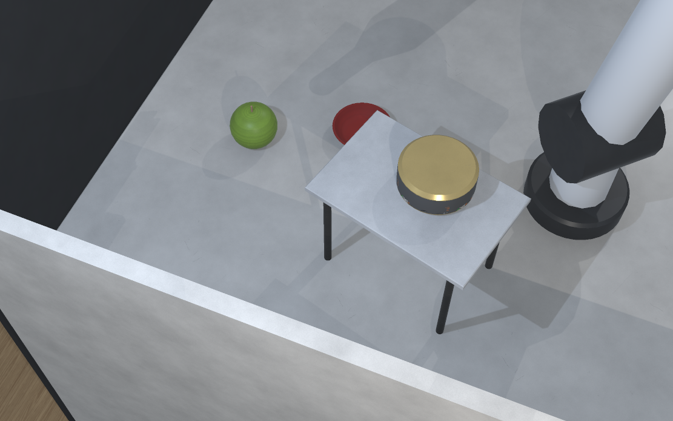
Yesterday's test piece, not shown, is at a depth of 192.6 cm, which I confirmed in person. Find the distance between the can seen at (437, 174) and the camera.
Approx. 93.7 cm

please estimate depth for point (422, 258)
Approx. 92.2 cm

